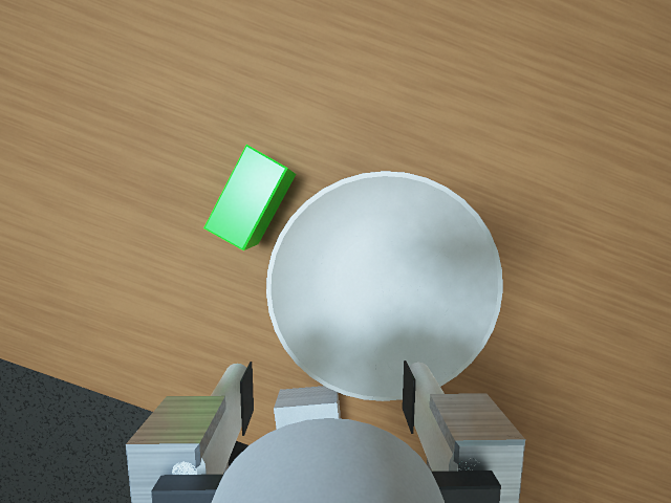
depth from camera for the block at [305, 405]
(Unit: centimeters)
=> Around 24.3 centimeters.
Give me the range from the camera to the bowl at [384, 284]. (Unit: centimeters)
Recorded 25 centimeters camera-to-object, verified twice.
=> That's given as 25 centimeters.
